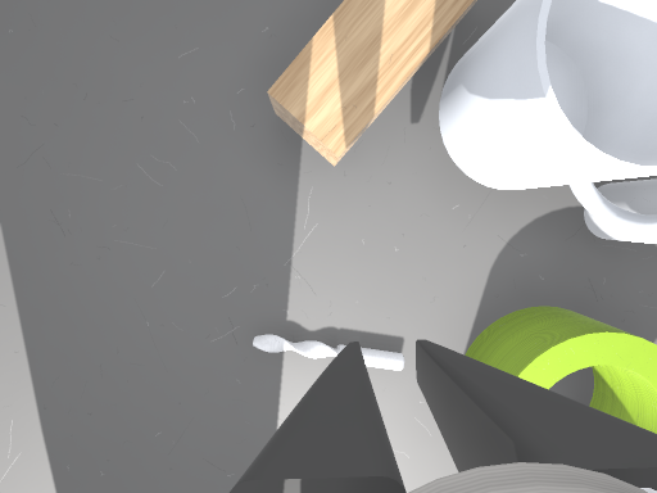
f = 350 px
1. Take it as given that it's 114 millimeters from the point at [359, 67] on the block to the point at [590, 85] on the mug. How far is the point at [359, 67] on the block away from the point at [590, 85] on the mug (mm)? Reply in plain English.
The distance from the point at [359, 67] on the block to the point at [590, 85] on the mug is 114 millimeters.
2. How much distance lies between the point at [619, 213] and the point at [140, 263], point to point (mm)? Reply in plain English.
Taking depth into account, the point at [619, 213] and the point at [140, 263] are 214 millimeters apart.
